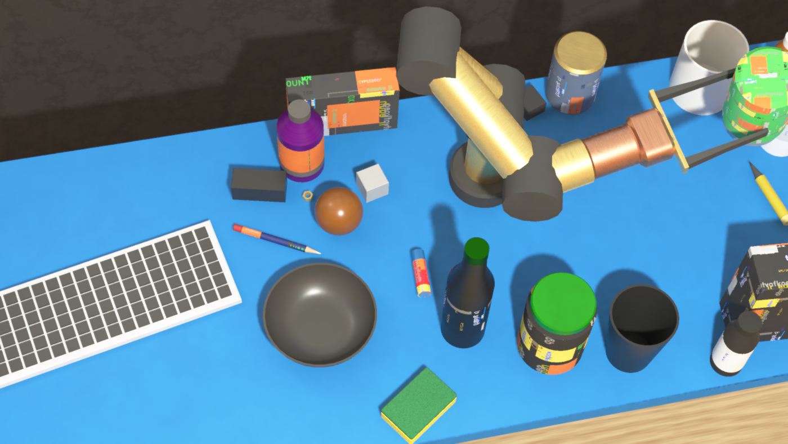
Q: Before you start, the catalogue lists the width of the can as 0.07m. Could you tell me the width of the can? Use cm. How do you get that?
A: Actual size ≈ 7.0 cm, as given
So the width is 7.0 cm.
